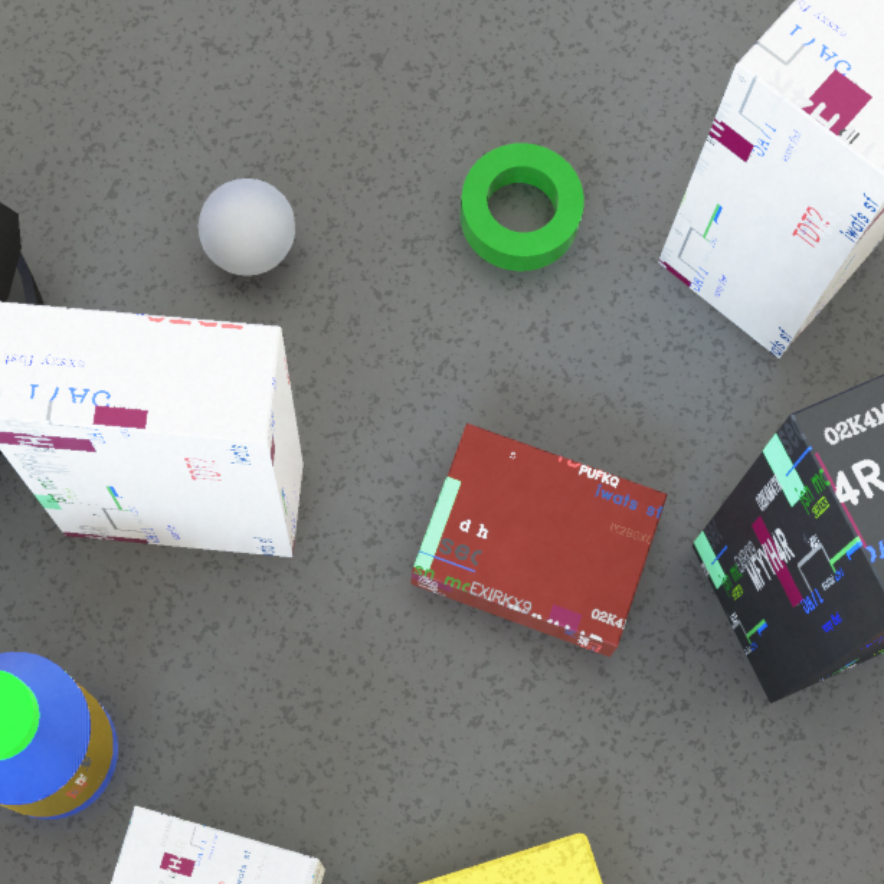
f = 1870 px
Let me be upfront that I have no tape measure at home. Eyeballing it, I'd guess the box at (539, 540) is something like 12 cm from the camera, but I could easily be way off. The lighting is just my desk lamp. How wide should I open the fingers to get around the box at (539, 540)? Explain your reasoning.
Depth: about 77.0 cm
Edge pixels: (438, 502), (640, 576)
Apparent size = sqrt((640 - 438)^2 + (576 - 502)^2) = 215 px
Physical size = depth * apparent size / focal length = 77.0 * 215 / 1870 = 8.9 cm
